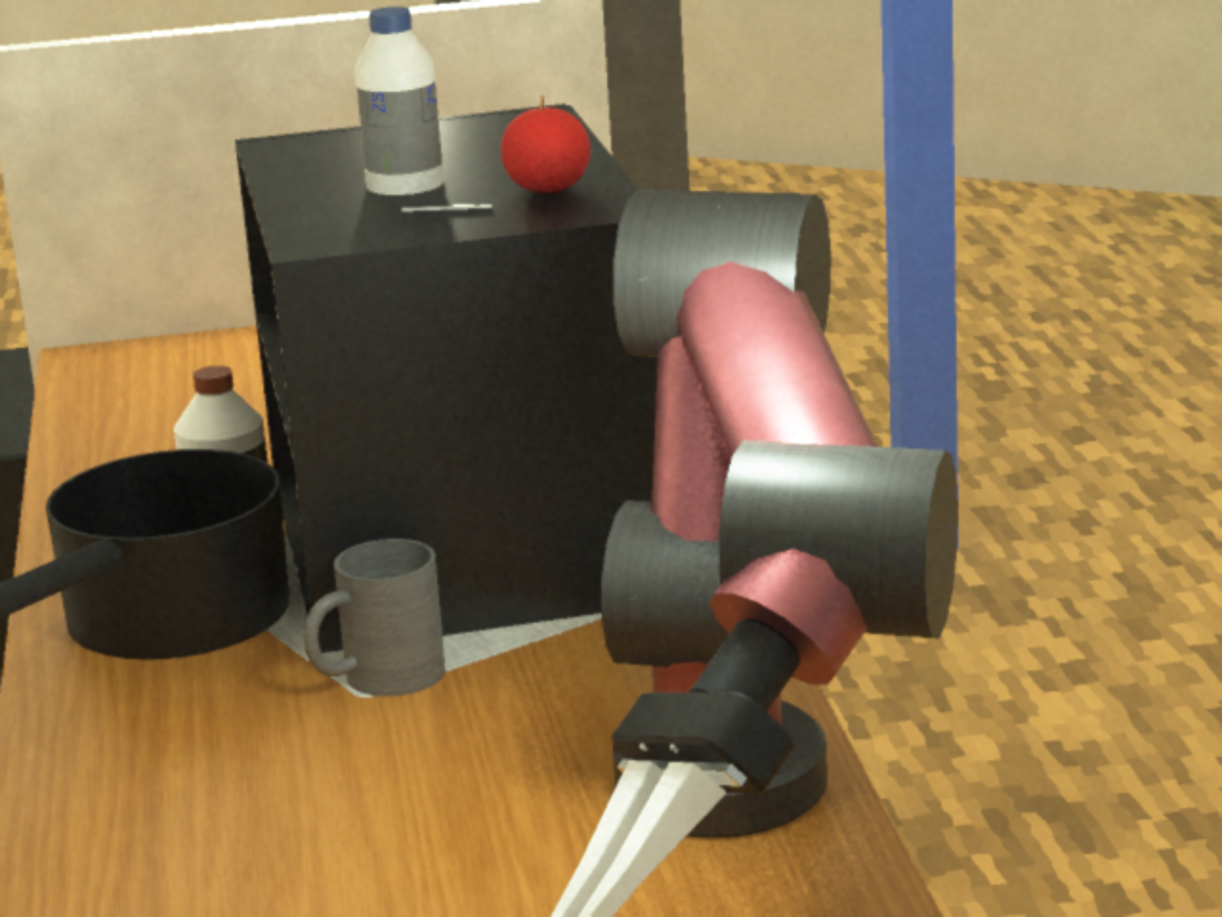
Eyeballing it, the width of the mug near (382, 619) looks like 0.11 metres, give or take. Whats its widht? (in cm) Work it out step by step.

Distance ≈ 180.5 cm
Opposite edges: (306, 625), (439, 613)
Size in the image = √((439 - 306)² + (625 - 613)²) = 134 px
Focal length ≈ 2660 px
True size = distance × size in the image / focal length = 180.5 × 134 / 2660 = 9.1 cm
